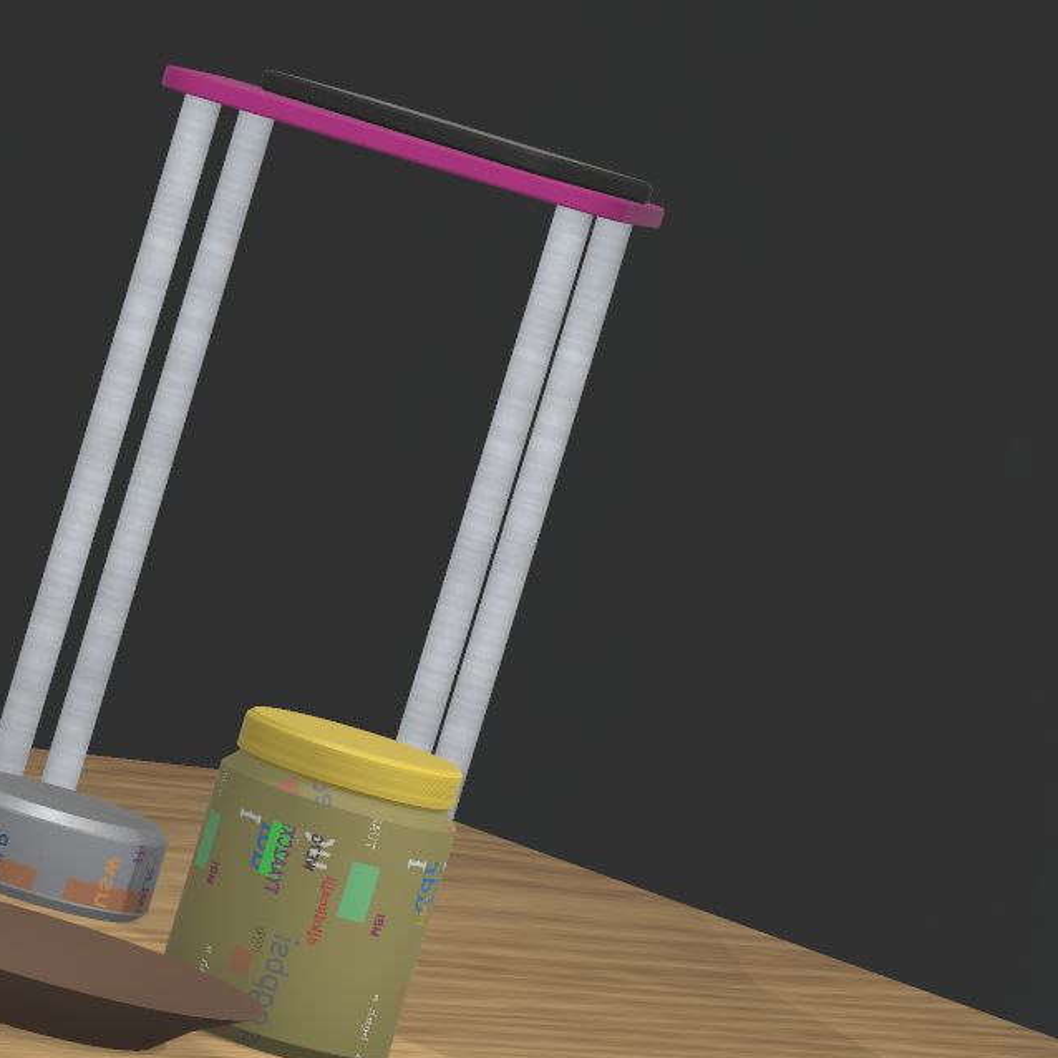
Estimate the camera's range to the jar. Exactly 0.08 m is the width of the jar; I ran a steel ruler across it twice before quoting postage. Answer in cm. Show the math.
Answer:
Physical size ≈ 8.0 cm (as stated)
Opposite edges: (195, 855), (426, 925)
Apparent size = sqrt((426 - 195)^2 + (925 - 855)^2) = 241 px
Focal length ≈ 7530 px
Depth = focal length * physical size / apparent size = 7530 * 8.0 / 241 = 250.0 cm
